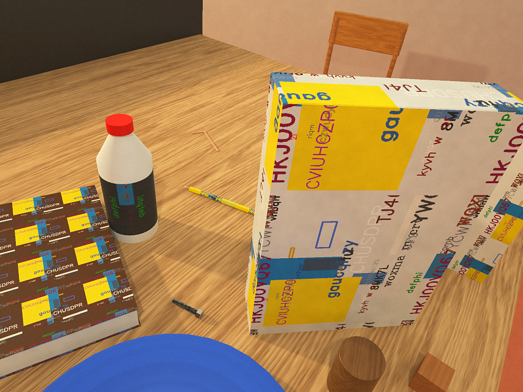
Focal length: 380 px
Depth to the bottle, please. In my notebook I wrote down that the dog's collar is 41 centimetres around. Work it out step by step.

Actual size ≈ 6.2 cm
Endpoints: (101, 183), (153, 173)
Size in the image = sqrt((153 - 101)^2 + (183 - 173)^2) = 53 px
Distance = focal length * actual size / size in the image = 380 * 6.2 / 53 = 44.5 cm
